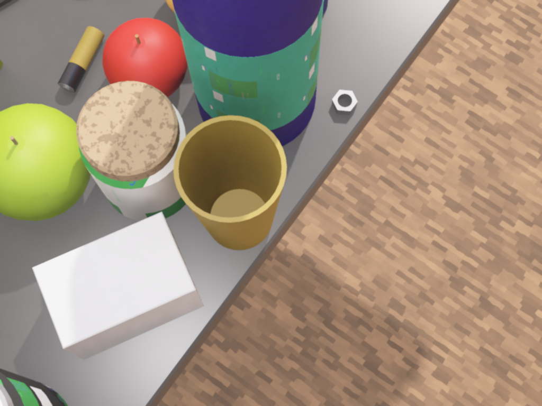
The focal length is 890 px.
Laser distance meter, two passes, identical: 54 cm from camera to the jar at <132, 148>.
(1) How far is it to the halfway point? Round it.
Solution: 27 cm
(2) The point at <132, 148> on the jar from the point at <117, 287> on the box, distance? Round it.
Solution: approx. 9 cm
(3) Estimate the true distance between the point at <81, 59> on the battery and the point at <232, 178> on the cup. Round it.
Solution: approx. 15 cm
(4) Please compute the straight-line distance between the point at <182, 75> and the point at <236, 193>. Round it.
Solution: approx. 9 cm
